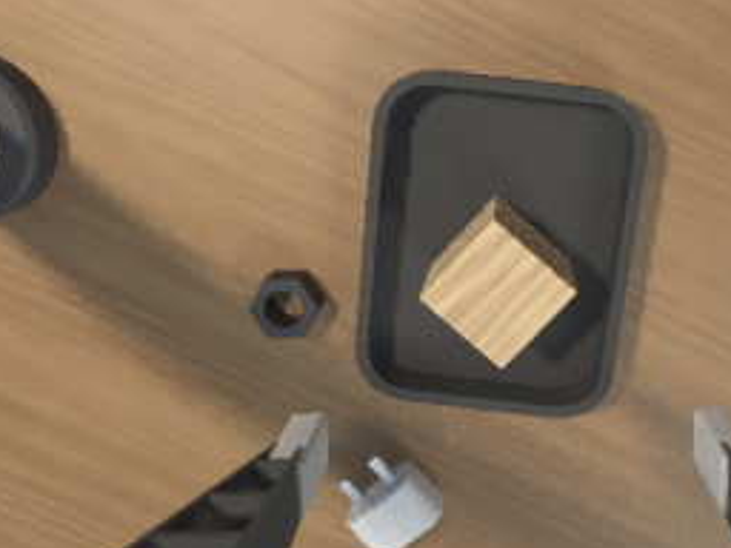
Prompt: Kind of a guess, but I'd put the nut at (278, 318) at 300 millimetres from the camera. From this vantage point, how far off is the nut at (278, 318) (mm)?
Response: 386 millimetres

